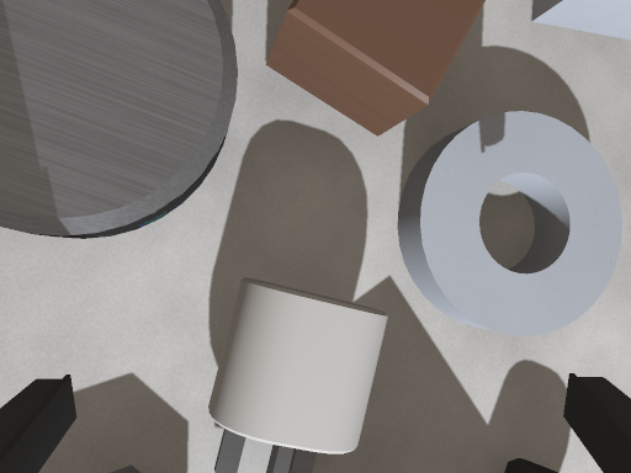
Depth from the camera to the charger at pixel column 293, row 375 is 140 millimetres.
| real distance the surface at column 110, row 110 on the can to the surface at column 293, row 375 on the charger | 79 millimetres. |
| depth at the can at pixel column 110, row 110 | 135 millimetres. |
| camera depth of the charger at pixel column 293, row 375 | 140 millimetres. |
